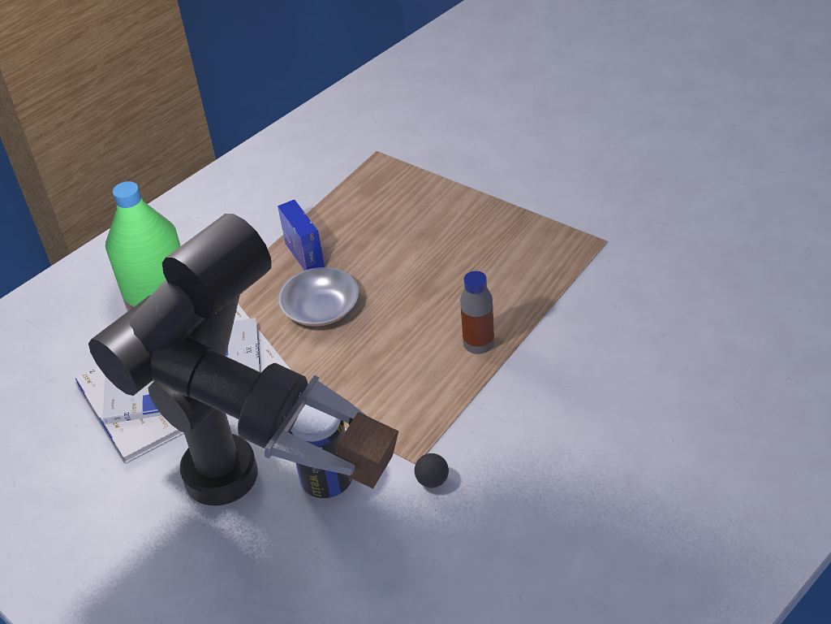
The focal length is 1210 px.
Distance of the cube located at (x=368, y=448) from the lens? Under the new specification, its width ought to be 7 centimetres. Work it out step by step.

True span ≈ 5.3 cm
Edges: (342, 438), (389, 461)
Span in the image = √((389 - 342)² + (461 - 438)²) = 52 px
Depth = focal length · true span / span in the image = 1210 · 5.3 / 52 = 123.3 cm
